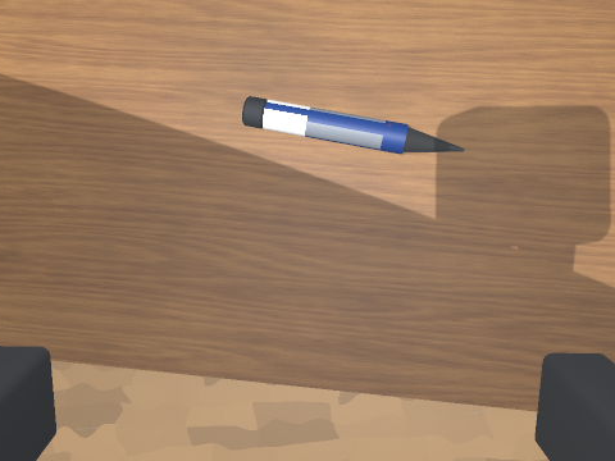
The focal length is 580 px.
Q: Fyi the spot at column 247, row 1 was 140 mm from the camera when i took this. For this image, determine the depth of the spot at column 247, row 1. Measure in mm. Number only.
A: 140
